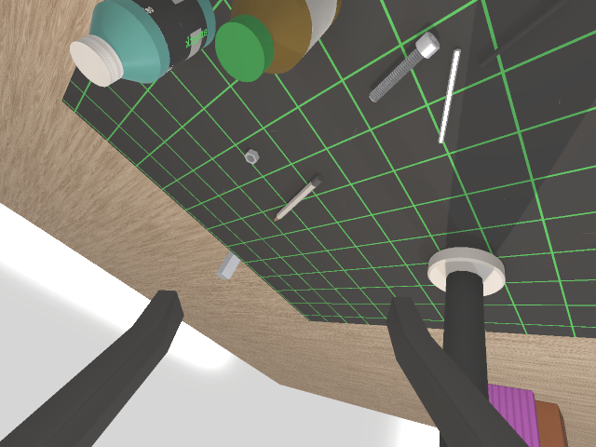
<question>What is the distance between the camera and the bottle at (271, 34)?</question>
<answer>159 millimetres</answer>
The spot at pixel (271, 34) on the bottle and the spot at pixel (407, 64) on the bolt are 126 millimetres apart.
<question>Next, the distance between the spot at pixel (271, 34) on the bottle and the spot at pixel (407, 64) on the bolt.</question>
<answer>126 millimetres</answer>
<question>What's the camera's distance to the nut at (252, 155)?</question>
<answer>371 millimetres</answer>
